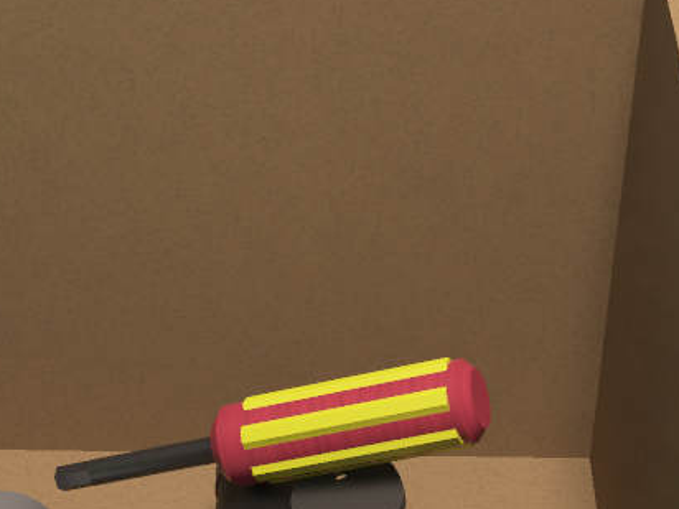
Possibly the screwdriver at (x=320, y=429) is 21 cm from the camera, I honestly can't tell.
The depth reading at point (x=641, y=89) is 57.7 cm.
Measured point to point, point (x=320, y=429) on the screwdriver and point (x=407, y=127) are 8.5 cm apart.
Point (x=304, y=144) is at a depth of 60 cm.
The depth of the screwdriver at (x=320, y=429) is 56.2 cm.
